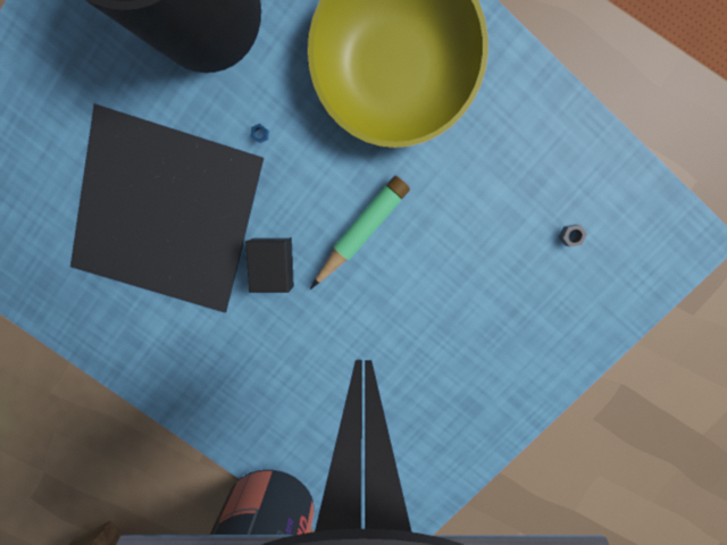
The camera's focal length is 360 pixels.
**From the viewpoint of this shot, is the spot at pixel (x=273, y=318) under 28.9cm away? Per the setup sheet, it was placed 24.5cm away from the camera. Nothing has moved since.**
Yes

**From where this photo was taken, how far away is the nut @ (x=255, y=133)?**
21.9cm

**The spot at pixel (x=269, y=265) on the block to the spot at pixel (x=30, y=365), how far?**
19.6cm

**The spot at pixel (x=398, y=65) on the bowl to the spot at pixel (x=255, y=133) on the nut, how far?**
9.2cm

